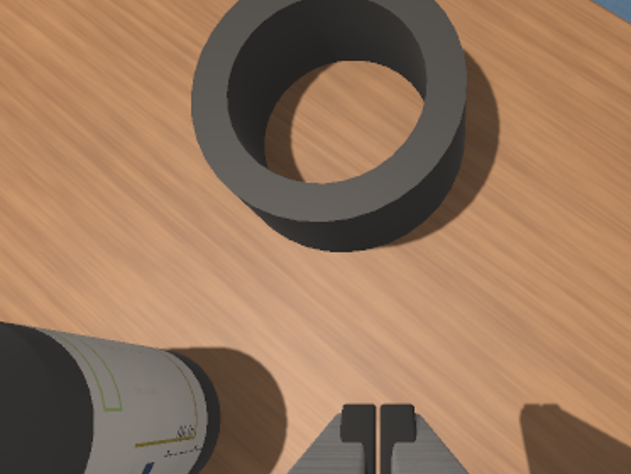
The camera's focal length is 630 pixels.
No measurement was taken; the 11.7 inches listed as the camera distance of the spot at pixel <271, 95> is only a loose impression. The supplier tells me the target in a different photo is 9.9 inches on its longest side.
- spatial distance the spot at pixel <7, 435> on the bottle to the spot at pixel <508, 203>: 7.8 inches.
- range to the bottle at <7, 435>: 5.9 inches.
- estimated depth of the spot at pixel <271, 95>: 11.3 inches.
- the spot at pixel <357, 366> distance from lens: 10.1 inches.
